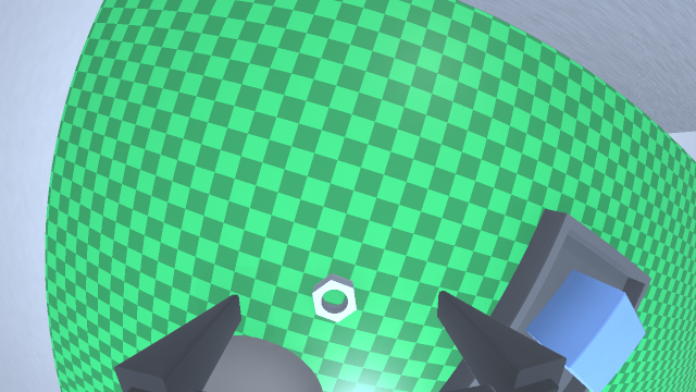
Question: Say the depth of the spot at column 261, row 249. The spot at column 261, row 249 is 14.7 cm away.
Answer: 14.7 cm

